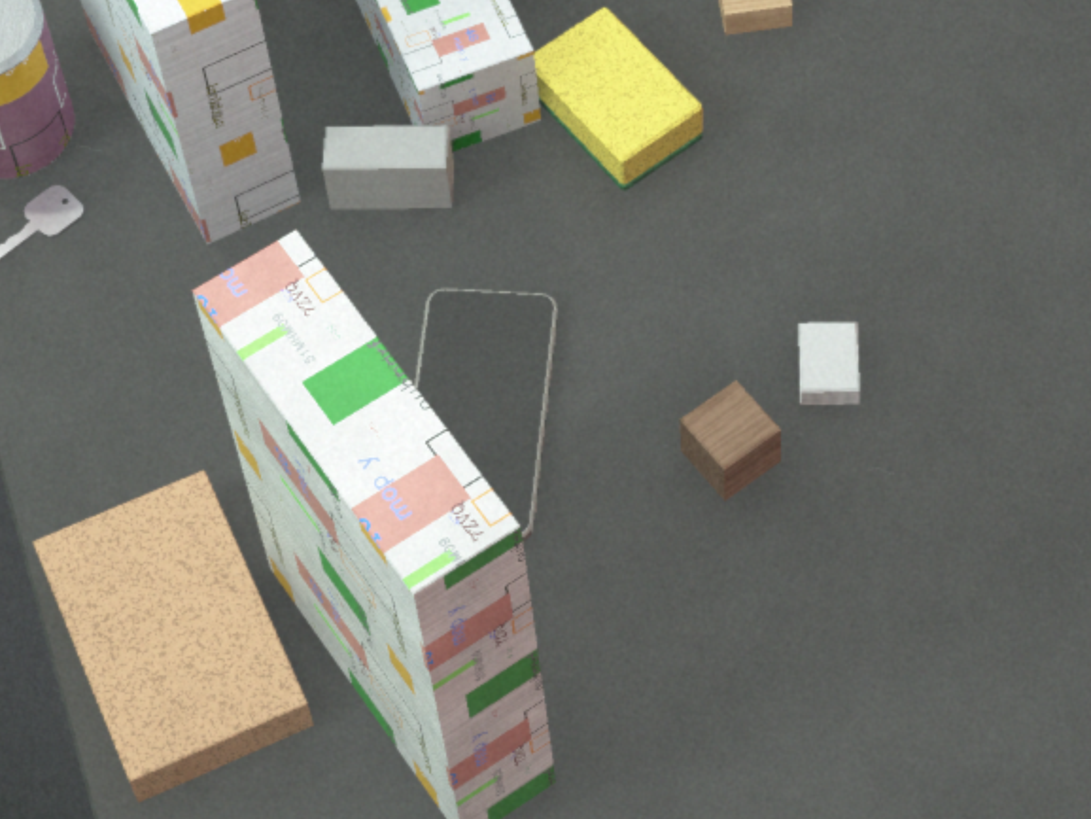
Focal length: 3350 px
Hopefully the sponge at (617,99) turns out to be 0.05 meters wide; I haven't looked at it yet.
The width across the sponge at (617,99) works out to 0.07 meters.
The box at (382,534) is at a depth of 1.48 meters.
